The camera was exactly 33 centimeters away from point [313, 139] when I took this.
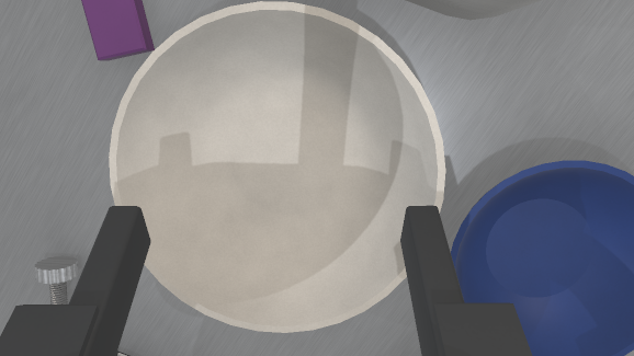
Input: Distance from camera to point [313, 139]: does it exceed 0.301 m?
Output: Yep.
